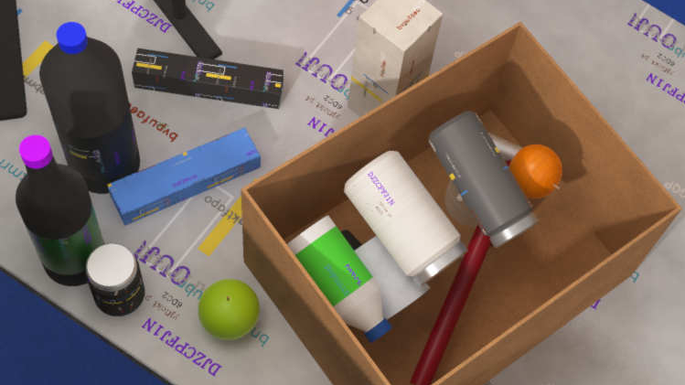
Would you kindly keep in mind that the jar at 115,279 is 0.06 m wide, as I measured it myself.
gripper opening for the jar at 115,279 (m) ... 0.06
